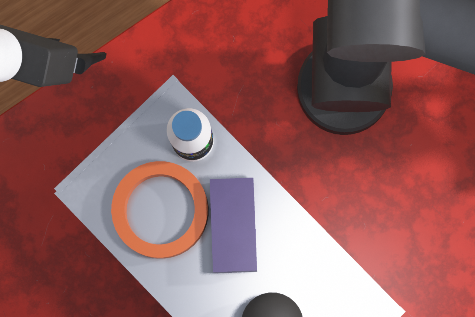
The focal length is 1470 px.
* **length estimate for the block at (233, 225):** 0.1 meters
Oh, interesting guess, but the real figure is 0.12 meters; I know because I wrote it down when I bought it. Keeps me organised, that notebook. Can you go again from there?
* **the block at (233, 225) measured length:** 0.12 meters
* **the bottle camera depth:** 1.79 meters
